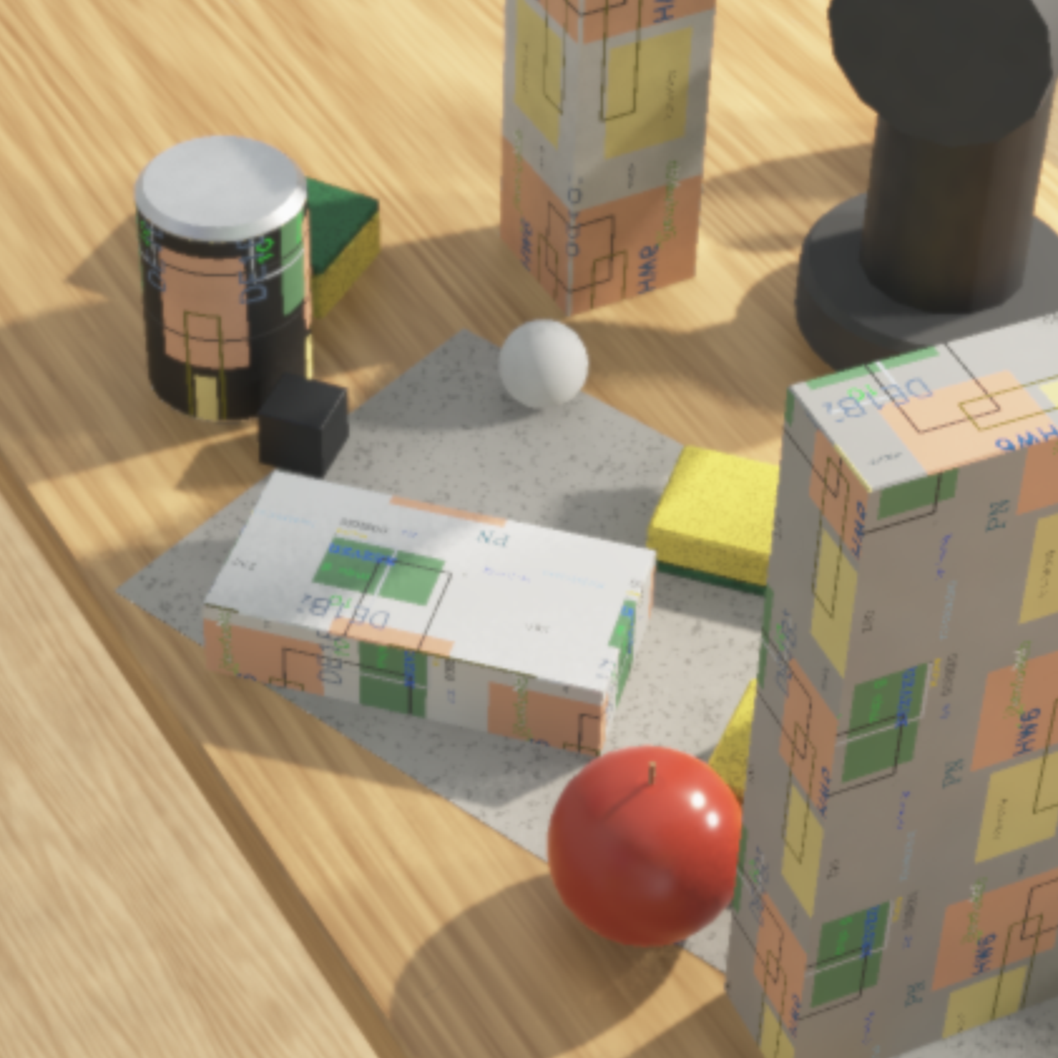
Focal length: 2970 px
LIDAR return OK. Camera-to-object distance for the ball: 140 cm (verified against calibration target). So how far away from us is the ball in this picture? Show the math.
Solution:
Depth = 140.0 cm, as given
So the depth is 140.0 cm.
